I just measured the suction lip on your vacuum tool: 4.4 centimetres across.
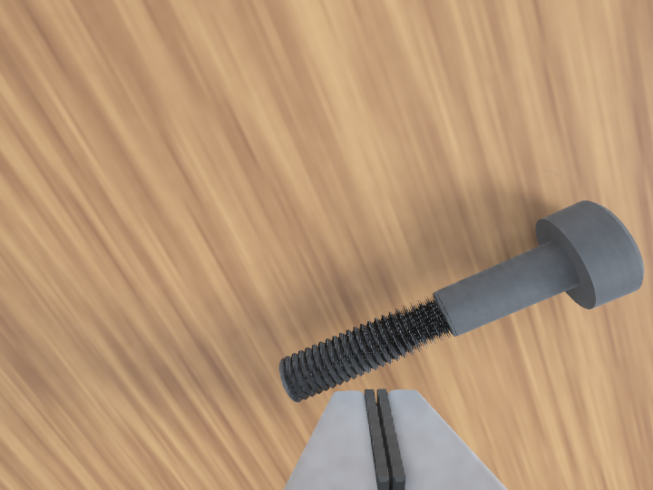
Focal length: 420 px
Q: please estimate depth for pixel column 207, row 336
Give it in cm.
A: about 9.6 centimetres
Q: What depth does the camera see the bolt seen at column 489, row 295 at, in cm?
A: about 7.8 centimetres
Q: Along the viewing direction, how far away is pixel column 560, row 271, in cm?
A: about 7.6 centimetres
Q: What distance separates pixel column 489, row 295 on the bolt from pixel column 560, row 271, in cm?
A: about 1.3 centimetres
